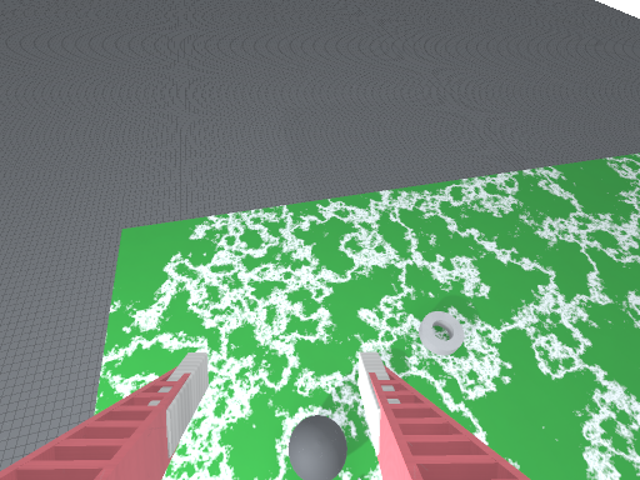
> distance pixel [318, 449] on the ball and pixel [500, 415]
About 0.257 m, straight-line.
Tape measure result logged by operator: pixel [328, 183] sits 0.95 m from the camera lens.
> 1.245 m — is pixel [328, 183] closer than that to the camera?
yes
